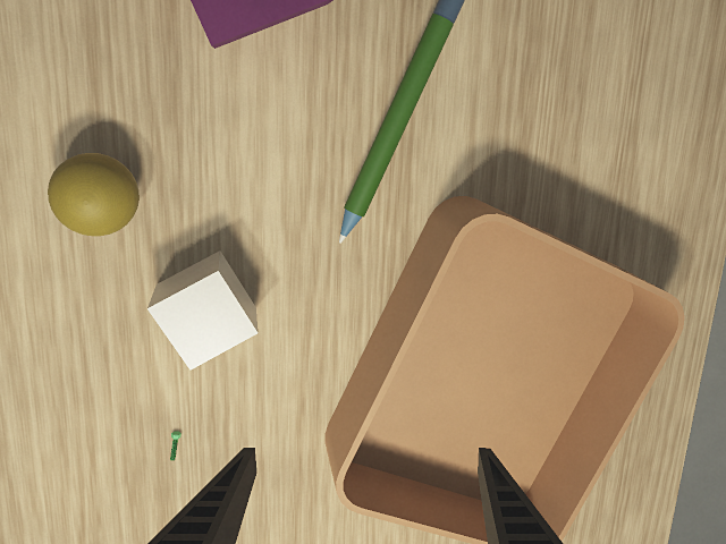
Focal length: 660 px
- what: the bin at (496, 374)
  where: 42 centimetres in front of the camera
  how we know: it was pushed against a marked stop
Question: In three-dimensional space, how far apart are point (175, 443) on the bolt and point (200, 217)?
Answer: Around 13.6 centimetres

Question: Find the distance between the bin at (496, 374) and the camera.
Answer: 42 centimetres

